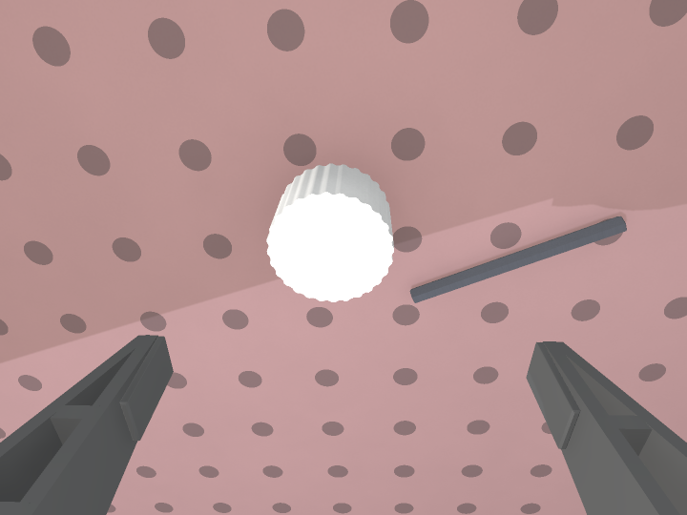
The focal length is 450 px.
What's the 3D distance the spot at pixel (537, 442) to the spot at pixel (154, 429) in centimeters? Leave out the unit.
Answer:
20.3
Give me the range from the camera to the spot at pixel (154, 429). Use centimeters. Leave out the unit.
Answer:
24
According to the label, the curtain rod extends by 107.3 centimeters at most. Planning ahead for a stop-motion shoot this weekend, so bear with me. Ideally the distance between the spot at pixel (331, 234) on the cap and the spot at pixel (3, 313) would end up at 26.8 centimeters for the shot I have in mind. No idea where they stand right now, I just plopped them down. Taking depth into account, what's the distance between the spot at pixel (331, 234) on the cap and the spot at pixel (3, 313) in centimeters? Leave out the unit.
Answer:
16.2
